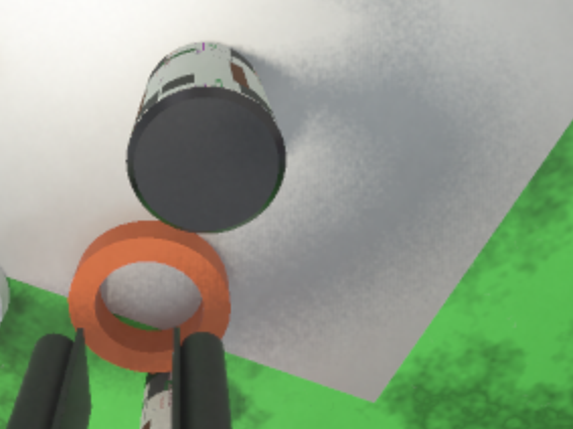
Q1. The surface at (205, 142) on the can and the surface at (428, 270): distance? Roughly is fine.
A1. around 24 cm

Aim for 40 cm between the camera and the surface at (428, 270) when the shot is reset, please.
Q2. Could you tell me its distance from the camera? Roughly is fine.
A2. around 44 cm

